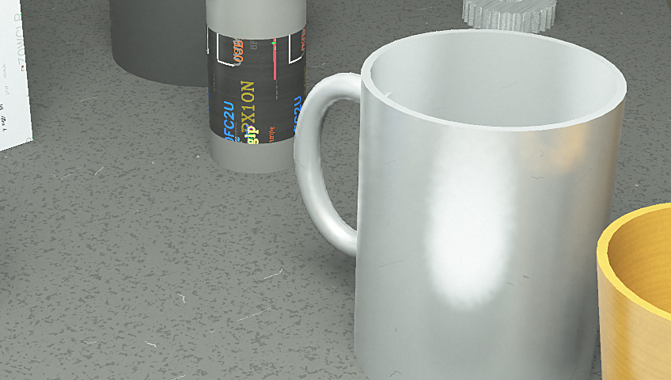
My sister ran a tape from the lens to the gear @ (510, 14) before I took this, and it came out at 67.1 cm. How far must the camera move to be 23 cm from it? 44.1 cm.
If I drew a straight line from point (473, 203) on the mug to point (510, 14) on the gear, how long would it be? Approx. 32.2 cm.
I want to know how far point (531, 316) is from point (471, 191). Approx. 4.4 cm.
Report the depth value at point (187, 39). Approx. 60.2 cm.
